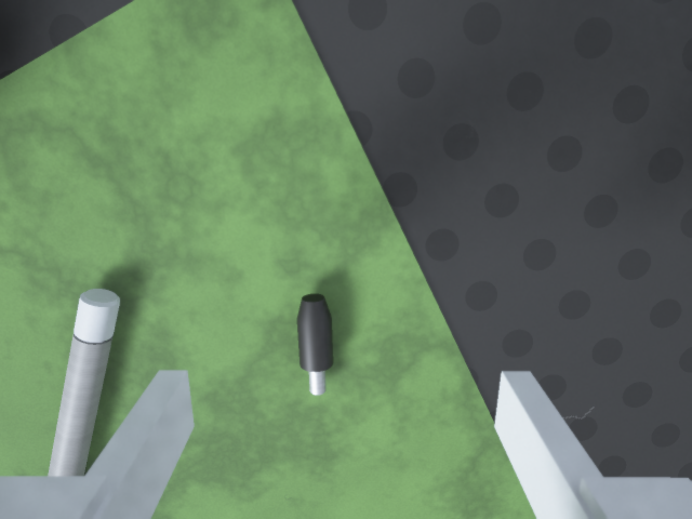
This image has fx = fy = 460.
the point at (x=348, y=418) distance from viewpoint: 16.6 cm
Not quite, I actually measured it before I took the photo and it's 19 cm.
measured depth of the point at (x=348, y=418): 19 cm
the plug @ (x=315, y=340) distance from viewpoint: 16.4 cm
